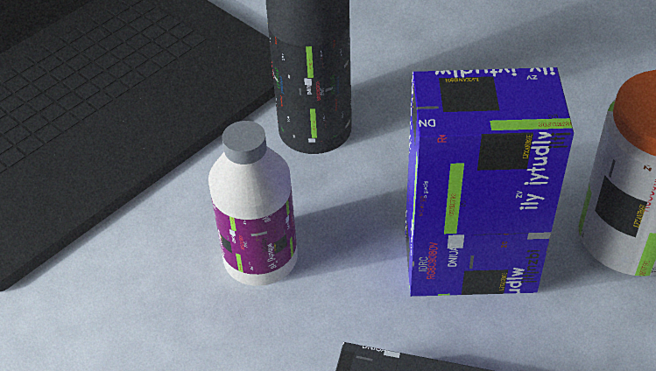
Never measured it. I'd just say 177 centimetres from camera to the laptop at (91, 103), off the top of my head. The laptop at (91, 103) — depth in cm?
The laptop at (91, 103) sits about 87 centimetres away.
